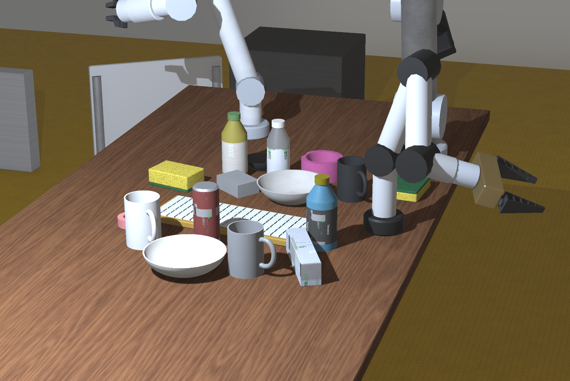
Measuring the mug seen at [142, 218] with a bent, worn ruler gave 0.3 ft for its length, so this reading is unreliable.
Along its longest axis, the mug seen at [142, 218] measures 0.4 ft.
